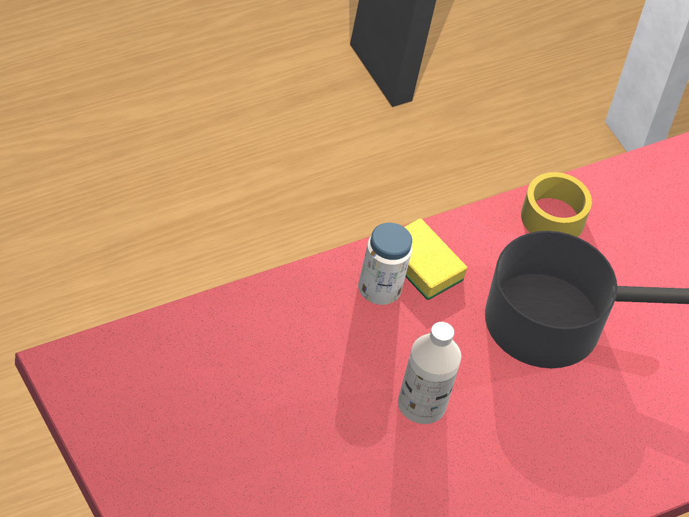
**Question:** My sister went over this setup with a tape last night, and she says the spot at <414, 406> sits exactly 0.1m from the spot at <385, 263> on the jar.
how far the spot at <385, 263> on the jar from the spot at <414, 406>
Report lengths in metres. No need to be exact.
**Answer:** It's 0.1m.

